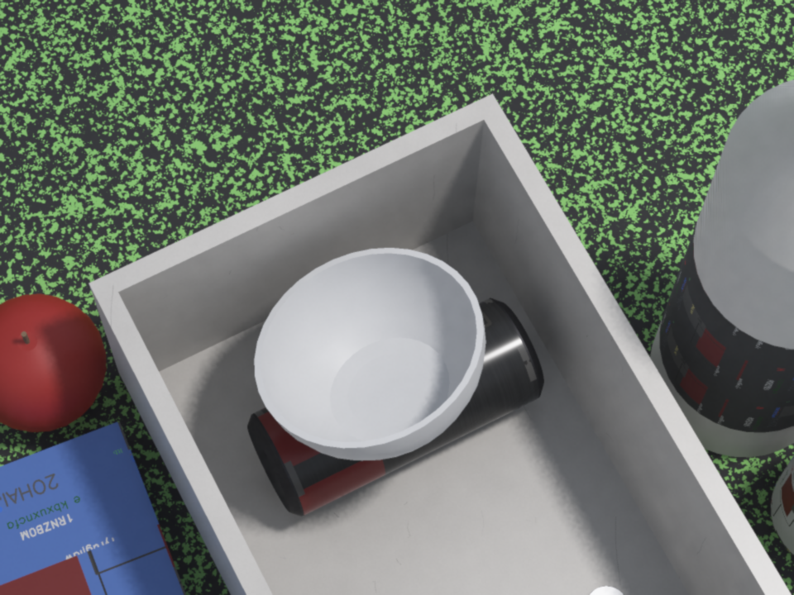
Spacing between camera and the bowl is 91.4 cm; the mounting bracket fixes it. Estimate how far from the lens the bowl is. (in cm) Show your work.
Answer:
Depth ≈ 91.4 cm (from the question)
Answer: 91.4 cm
